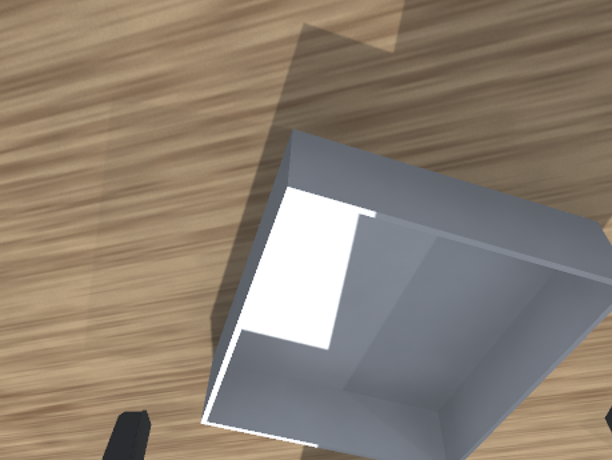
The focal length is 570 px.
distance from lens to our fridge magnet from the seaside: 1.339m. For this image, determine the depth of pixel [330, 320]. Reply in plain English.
0.288m, roughly.
